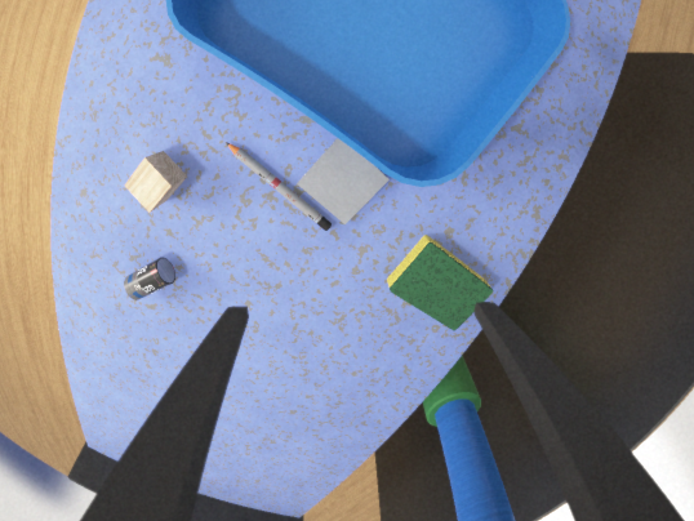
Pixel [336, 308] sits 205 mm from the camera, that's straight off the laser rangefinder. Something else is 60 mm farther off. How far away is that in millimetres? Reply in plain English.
That would be 265 mm.
